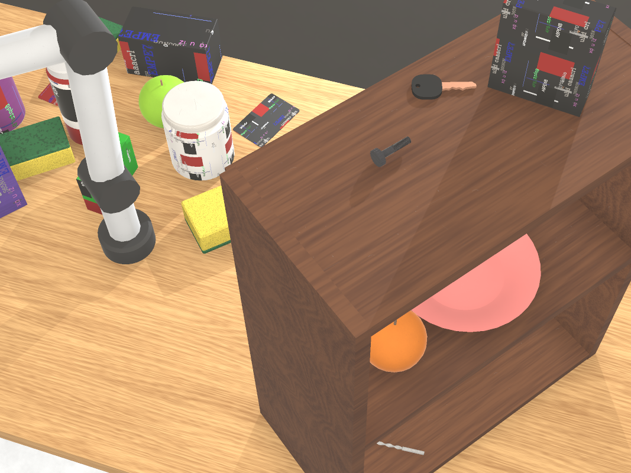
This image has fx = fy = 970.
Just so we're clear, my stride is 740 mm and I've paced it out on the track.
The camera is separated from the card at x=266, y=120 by 1370 mm.
